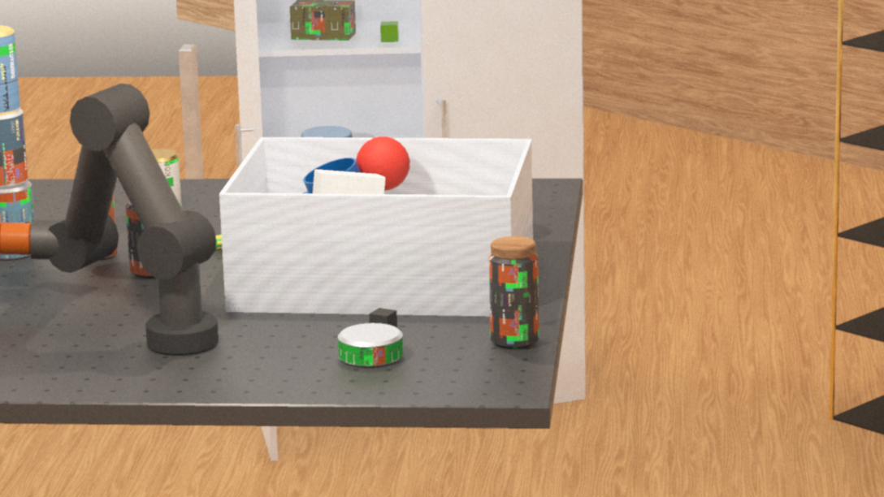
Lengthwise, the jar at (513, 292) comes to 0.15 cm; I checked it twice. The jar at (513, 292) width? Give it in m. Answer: 0.06 metres
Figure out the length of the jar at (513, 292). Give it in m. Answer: About 0.15 metres, going by the photo. Is 0.15 cm a typo?
